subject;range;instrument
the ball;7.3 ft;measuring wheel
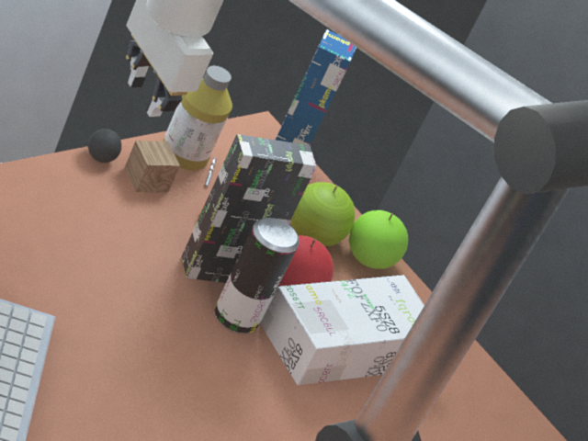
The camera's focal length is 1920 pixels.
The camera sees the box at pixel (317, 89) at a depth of 7.5 ft.
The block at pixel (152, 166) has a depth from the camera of 7.3 ft.
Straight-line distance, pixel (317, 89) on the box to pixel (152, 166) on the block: 0.8 ft.
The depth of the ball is 7.3 ft.
